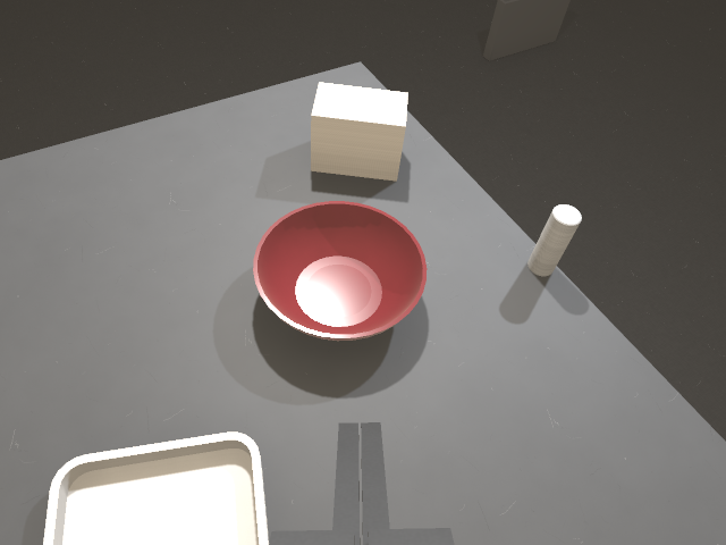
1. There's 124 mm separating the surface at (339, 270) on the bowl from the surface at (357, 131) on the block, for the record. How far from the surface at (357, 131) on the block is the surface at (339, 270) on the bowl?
124 mm
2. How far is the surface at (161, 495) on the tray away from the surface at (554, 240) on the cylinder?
327 mm
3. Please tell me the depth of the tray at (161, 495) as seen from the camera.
349 mm
